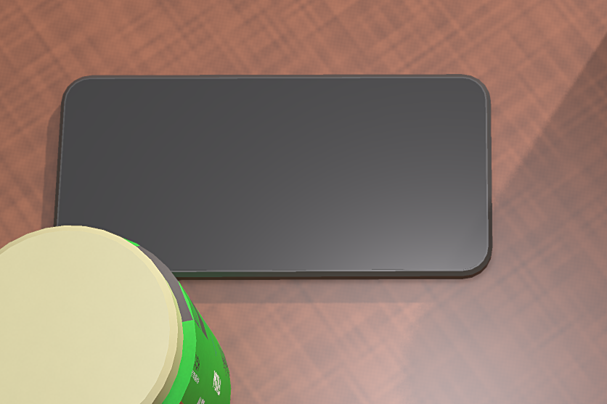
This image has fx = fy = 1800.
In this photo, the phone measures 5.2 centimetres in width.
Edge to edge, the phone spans 5.2 centimetres.
